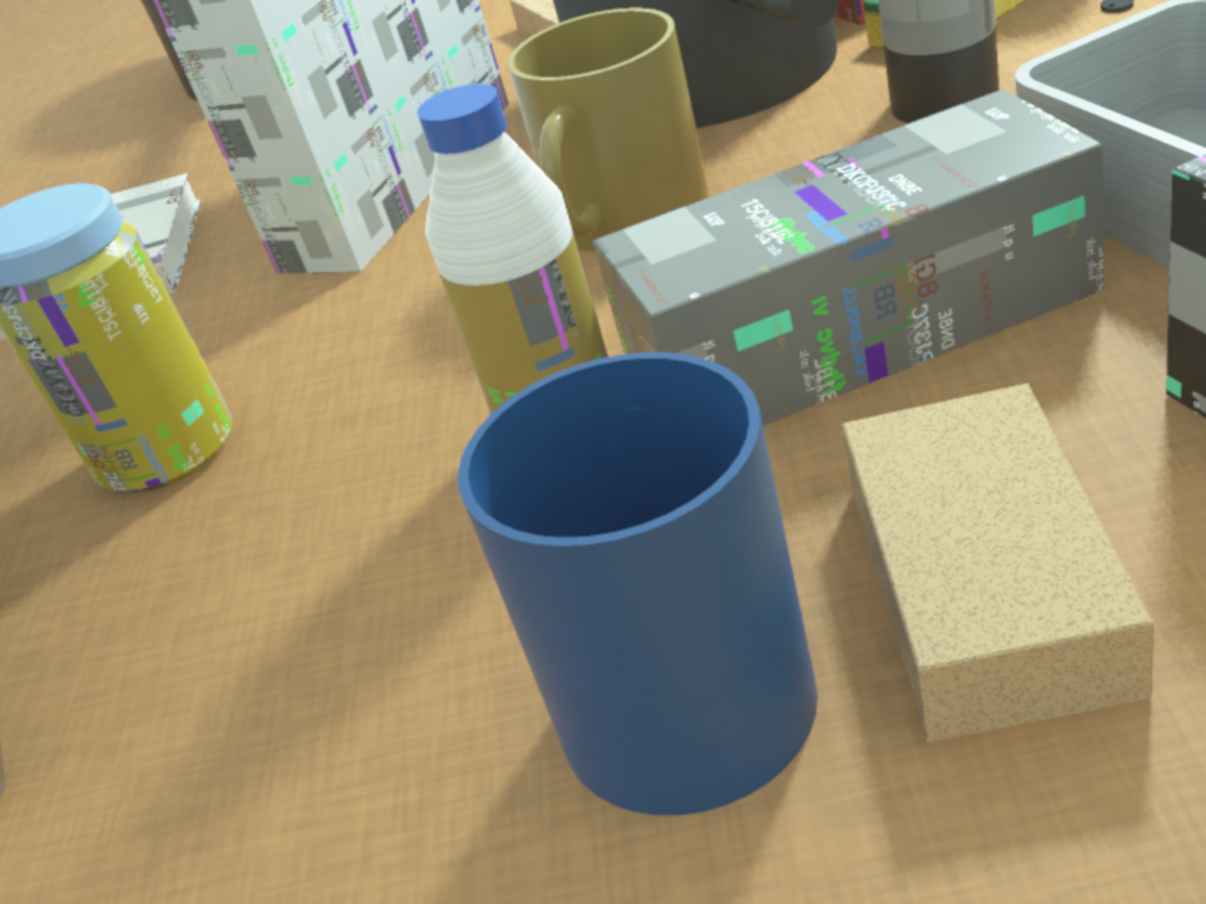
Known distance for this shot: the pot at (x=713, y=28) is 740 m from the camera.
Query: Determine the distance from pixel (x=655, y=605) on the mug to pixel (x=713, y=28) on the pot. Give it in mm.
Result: Approx. 494 mm.
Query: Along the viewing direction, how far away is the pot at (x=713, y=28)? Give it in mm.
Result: 740 m can't be right. It looks like about 743 mm.
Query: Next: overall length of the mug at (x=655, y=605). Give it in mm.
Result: Approx. 139 mm.
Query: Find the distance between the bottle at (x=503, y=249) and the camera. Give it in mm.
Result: Approx. 487 mm.
